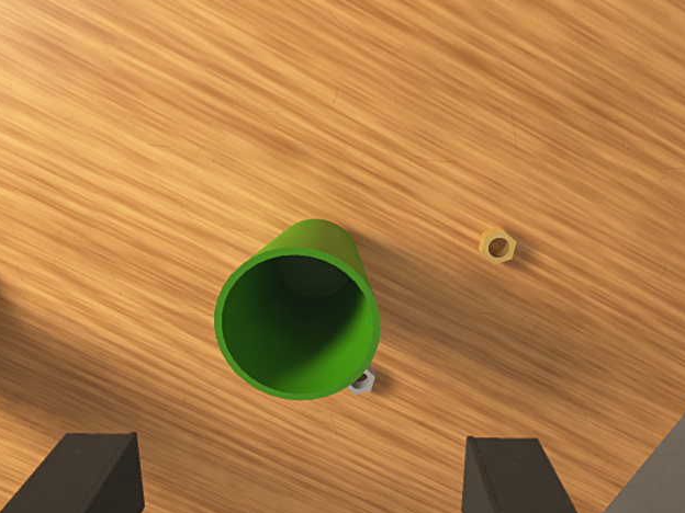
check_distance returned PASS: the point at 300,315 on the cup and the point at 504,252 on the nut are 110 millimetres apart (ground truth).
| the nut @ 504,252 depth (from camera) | 289 millimetres |
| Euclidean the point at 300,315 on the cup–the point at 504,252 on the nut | 110 millimetres |
